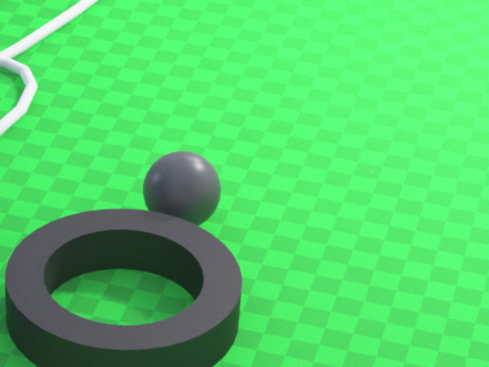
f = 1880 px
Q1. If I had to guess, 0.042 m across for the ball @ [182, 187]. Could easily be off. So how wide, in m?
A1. Approximately 0.038 m.

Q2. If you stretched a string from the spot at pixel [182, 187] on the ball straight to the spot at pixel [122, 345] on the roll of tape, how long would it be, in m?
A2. Approximately 0.121 m.

